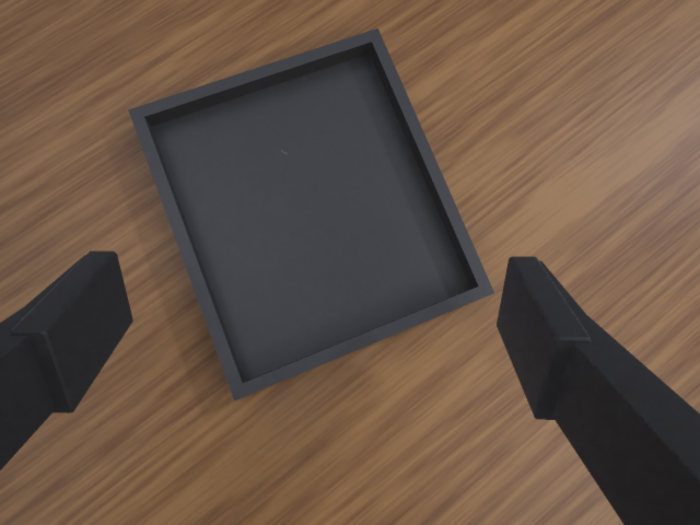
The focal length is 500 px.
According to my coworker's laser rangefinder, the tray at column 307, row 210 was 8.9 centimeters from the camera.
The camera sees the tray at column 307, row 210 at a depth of 8.9 centimeters.
